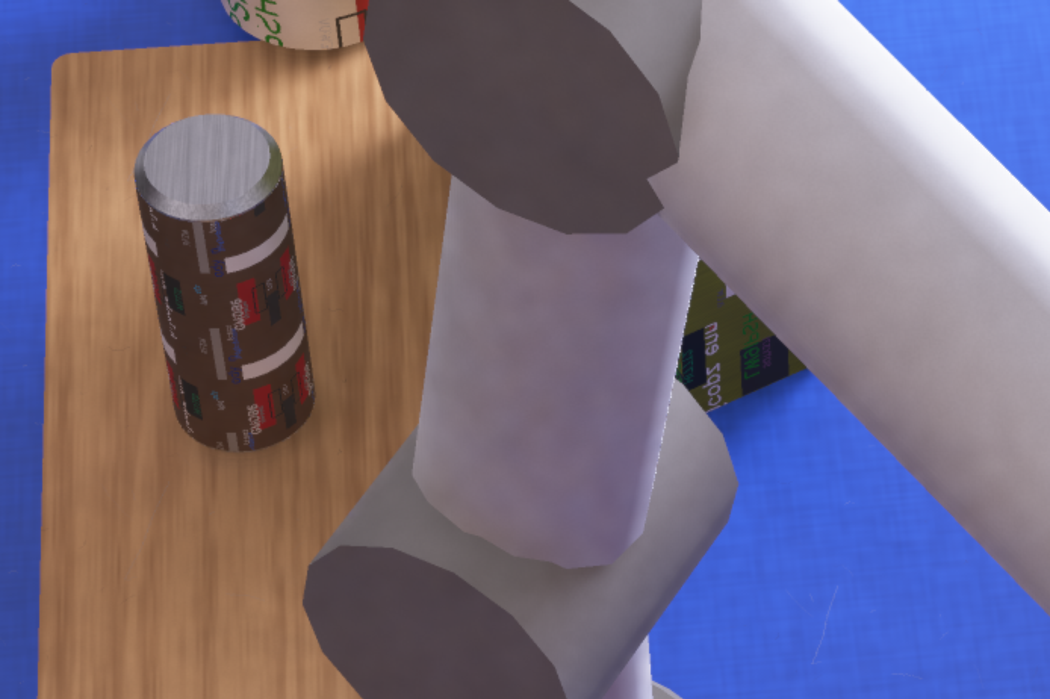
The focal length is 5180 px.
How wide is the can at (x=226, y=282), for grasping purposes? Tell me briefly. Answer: It's about 0.05 m across.
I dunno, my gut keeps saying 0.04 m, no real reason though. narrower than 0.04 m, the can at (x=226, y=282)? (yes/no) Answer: No
